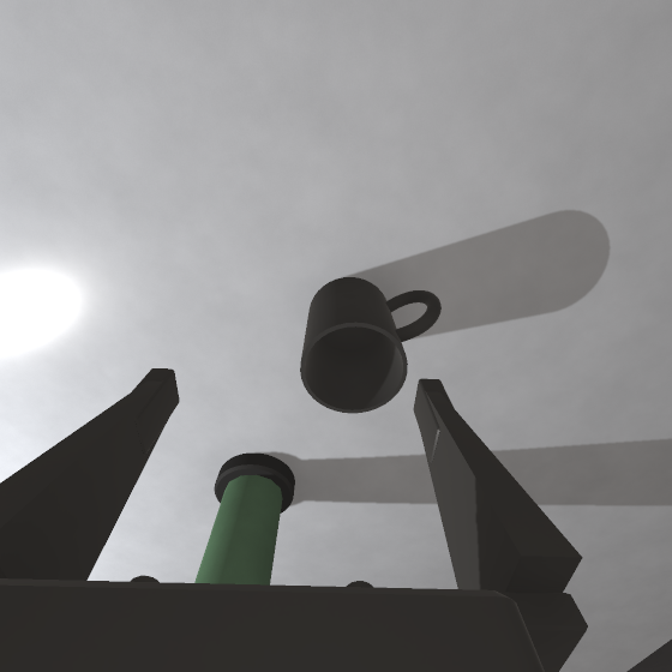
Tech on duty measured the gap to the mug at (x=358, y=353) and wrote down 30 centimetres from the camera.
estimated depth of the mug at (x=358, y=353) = 30 centimetres
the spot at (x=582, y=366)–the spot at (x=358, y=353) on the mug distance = 20.5 centimetres
